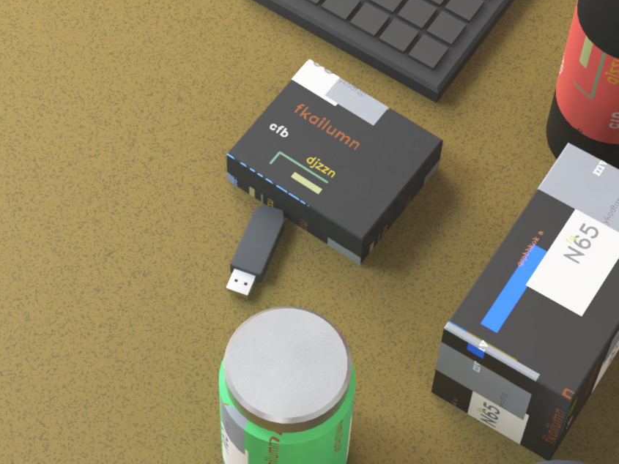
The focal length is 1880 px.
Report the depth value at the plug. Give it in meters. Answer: about 0.978 meters
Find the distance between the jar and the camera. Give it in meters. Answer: about 0.833 meters
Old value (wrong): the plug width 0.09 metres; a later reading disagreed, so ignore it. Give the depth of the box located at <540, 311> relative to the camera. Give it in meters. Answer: about 0.886 meters
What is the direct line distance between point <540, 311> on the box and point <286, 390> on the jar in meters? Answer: about 0.135 meters
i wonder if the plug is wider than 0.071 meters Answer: no
